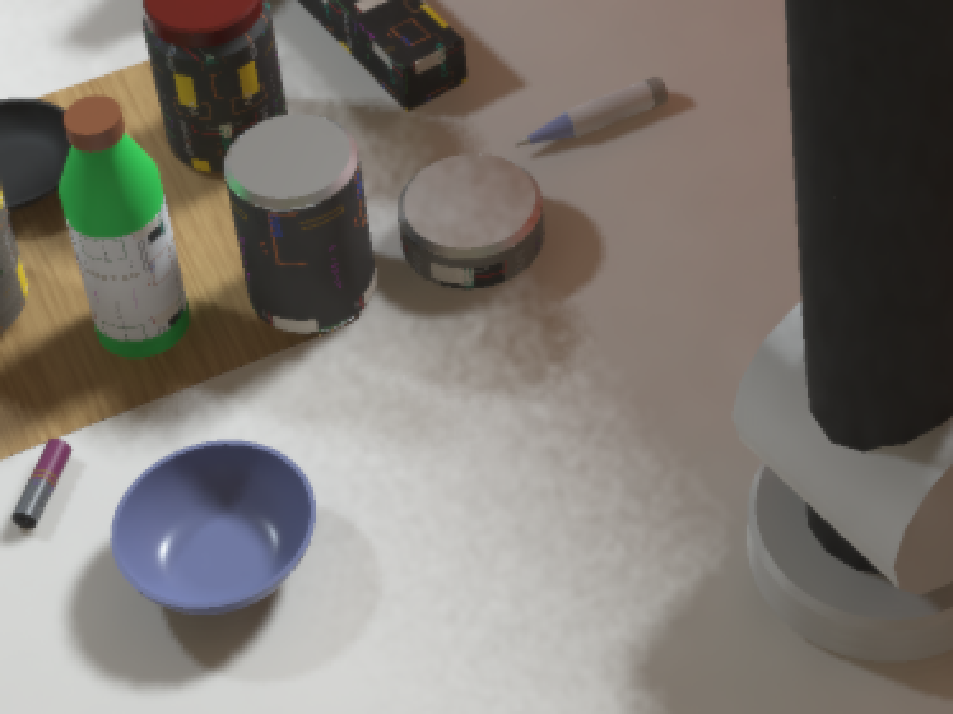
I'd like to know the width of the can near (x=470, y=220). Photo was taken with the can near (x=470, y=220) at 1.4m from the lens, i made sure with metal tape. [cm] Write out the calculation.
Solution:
Distance from the camera ≈ 140.0 cm (from the question)
Endpoints: (398, 221), (541, 221)
Size in the image = 541 − 398 = 143 px
Focal length ≈ 2330 px
Real size = distance from the camera × size in the image / focal length = 140.0 × 143 / 2330 = 8.6 cm
